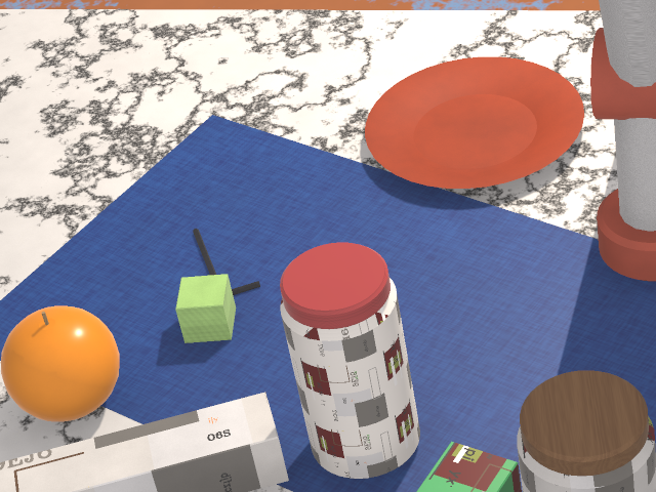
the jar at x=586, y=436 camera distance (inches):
39.6
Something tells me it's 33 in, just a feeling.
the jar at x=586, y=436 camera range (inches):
39.6
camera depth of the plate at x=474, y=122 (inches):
56.4
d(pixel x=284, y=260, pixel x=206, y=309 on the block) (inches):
3.8
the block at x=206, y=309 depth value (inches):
49.9
